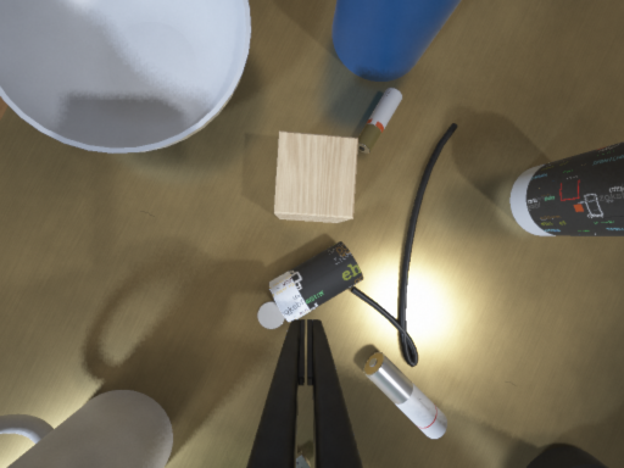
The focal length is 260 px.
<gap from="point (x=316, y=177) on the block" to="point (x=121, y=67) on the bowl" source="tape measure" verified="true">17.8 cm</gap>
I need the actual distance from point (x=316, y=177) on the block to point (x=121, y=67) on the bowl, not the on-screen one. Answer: 17.8 cm
